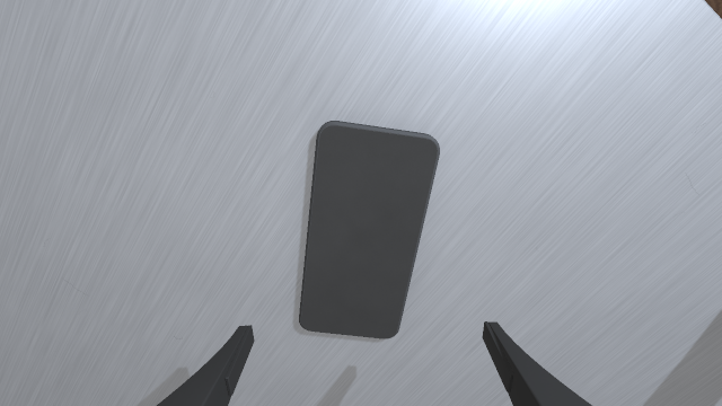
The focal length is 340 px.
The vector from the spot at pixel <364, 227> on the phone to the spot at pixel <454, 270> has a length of 7.5 cm.
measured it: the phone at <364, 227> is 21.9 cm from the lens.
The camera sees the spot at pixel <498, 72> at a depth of 19.4 cm.
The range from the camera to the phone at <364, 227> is 21.9 cm.
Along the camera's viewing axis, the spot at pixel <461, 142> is 20.8 cm out.
